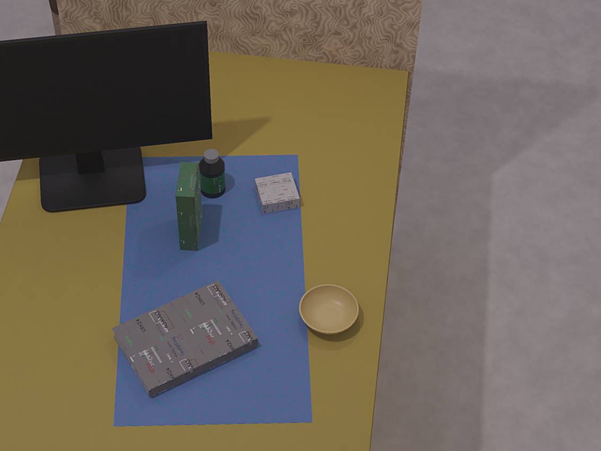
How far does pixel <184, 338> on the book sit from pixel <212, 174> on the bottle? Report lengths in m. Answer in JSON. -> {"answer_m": 0.38}
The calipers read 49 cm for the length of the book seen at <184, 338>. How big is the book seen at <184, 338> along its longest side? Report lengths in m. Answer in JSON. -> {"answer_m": 0.49}
